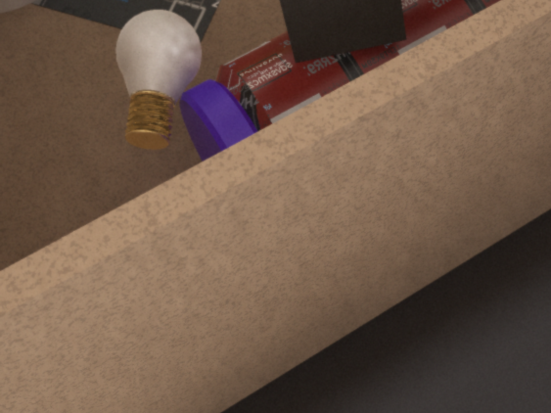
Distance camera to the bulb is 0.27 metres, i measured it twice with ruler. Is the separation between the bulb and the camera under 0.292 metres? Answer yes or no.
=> yes
